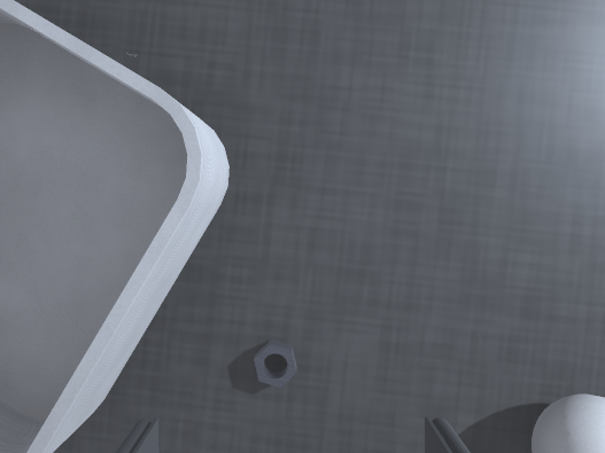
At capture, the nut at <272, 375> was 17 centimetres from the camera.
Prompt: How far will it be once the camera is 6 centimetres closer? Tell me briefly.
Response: That would be 11 centimetres.

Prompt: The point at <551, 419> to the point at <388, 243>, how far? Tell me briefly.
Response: It comes to 6.5 centimetres.

